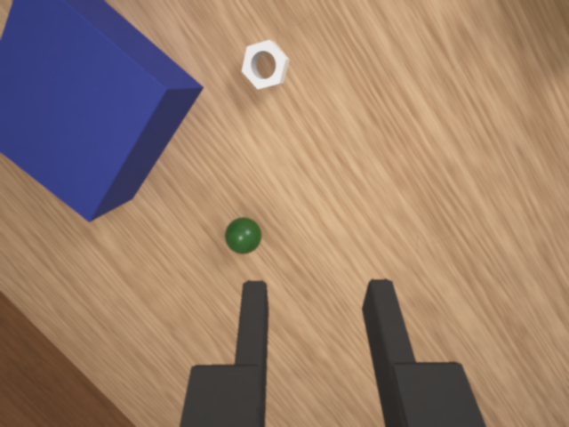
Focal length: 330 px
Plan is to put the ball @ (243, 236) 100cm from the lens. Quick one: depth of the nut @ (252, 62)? 32.4cm from the camera.
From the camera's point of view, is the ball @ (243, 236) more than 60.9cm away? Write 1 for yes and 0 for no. 0
